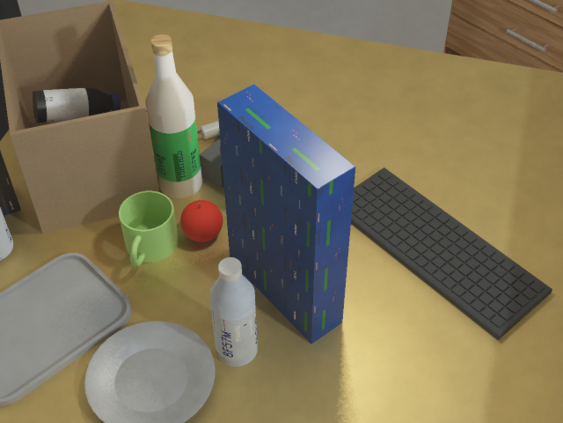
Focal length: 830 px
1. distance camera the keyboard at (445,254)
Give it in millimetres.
1316 millimeters
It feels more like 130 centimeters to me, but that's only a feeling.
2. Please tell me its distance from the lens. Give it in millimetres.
1316 millimeters
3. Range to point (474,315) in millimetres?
1241 millimeters
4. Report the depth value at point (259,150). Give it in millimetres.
1055 millimeters
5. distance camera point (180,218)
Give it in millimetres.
1337 millimeters
